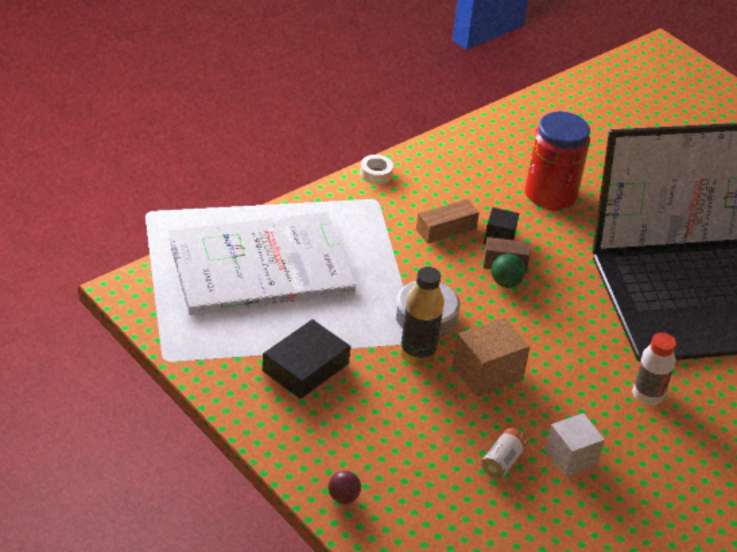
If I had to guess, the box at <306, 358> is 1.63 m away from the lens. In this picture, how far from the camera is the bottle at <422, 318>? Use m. The range from the camera to the bottle at <422, 318> is 1.96 m.
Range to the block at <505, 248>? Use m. The camera depth at the block at <505, 248> is 2.15 m.
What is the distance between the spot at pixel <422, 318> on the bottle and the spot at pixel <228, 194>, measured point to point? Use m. As the crow flies, the spot at pixel <422, 318> on the bottle to the spot at pixel <228, 194> is 1.47 m.
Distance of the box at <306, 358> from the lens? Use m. The distance from the camera to the box at <306, 358> is 1.96 m.
